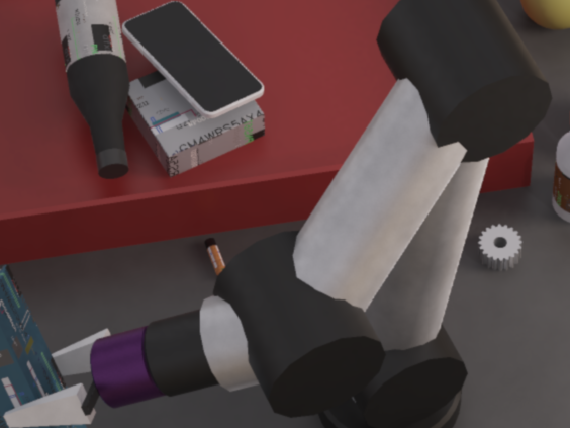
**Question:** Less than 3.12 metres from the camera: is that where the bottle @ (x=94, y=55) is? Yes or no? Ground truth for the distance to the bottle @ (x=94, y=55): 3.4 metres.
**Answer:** No.

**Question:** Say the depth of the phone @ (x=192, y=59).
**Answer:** Depth: 3.44 metres.

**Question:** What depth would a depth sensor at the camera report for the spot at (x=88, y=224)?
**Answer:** Depth: 3.33 metres.

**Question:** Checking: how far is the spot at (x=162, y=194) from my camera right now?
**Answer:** The camera is 3.31 metres from the spot at (x=162, y=194).

